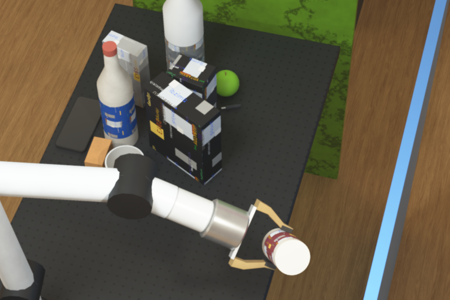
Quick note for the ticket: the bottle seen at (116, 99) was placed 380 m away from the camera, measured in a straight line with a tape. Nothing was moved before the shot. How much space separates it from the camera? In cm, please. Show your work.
380 m can't be right, so I'll go by the picture.
Actual span: about 7.3 cm
Endpoints: (98, 96), (132, 91)
Apparent span = sqrt((132 - 98)^2 + (96 - 91)^2) = 34 px
Focal length: about 1130 px
Depth = focal length * actual span / apparent span = 1130 * 7.3 / 34 = 242.6 cm
